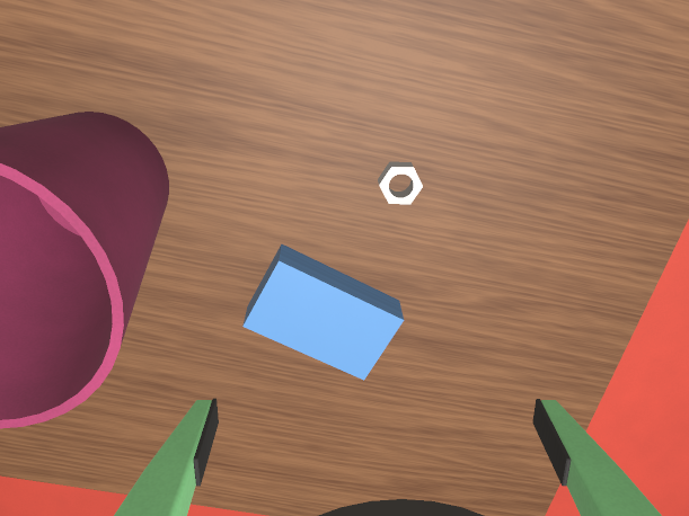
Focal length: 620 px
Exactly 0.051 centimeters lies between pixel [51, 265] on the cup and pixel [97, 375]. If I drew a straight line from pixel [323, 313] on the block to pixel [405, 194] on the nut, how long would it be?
about 6.3 centimeters
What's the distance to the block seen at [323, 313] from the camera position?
about 27 centimeters
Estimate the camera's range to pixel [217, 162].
about 26 centimeters
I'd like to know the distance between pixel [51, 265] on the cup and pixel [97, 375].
It looks closer to 9.2 centimeters, so I'd double-check that 0.051 centimeters.
